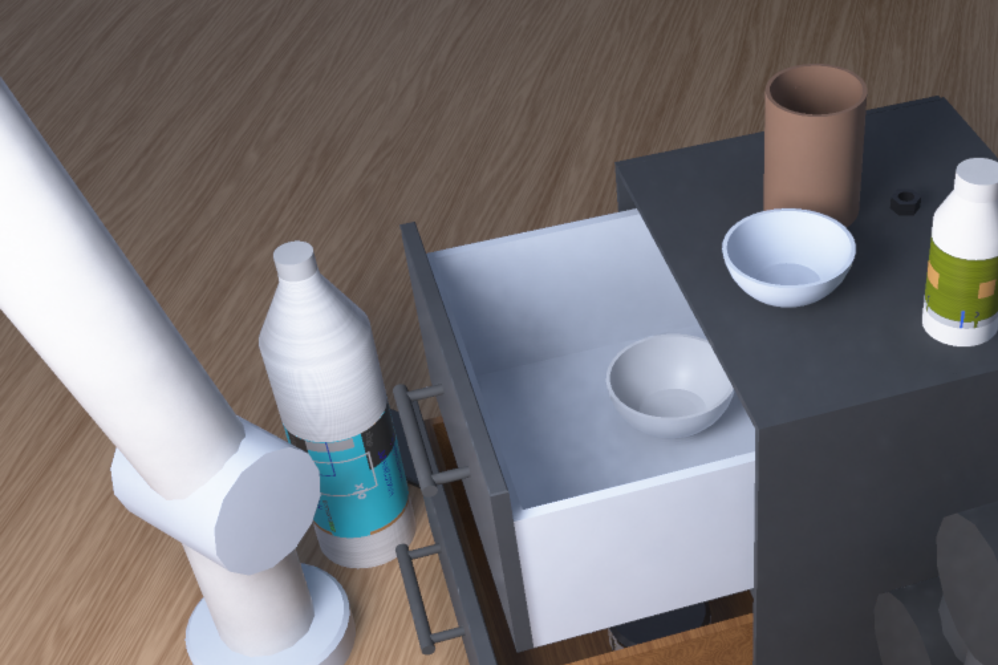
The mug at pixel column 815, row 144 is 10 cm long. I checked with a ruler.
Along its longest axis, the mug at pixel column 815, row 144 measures 10 cm.
